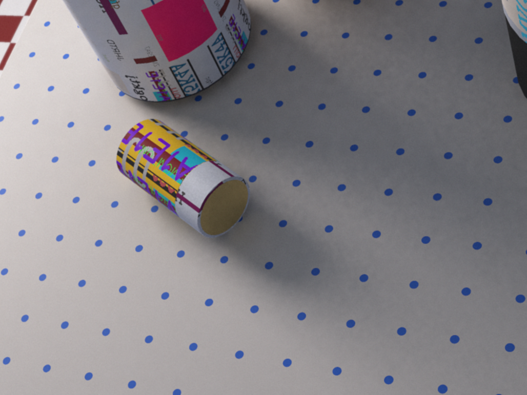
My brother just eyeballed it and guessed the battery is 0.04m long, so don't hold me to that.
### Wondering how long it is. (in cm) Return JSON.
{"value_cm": 5.5}

